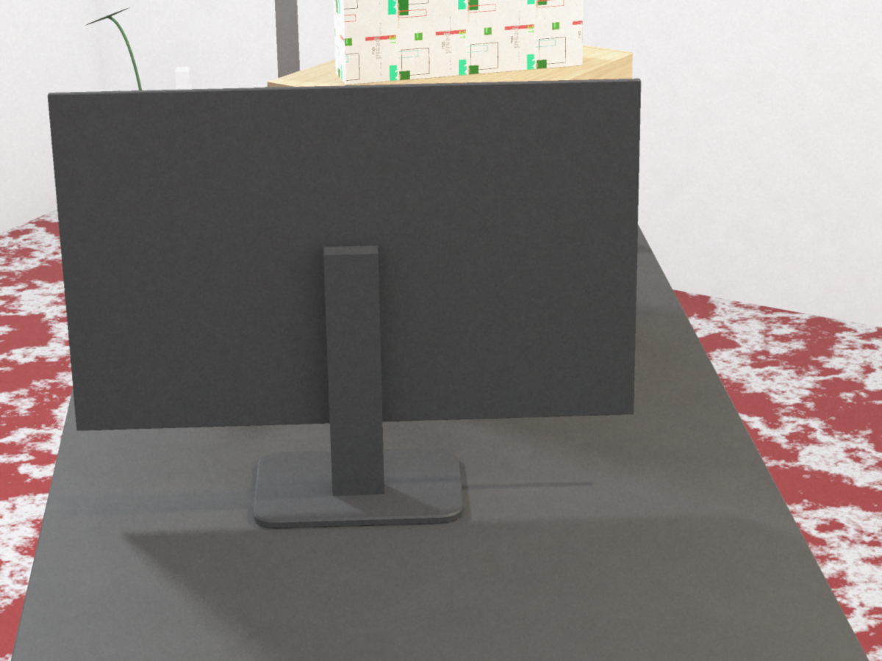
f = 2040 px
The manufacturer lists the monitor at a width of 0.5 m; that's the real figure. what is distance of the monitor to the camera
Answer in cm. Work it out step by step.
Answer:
Actual size ≈ 50.0 cm, as given
Edge pixels: (66, 312), (636, 299)
Size in pixels = √((636 - 66)² + (312 - 299)²) = 570 px
Depth = focal length × actual size / size in pixels = 2040 × 50.0 / 570 = 178.9 cm
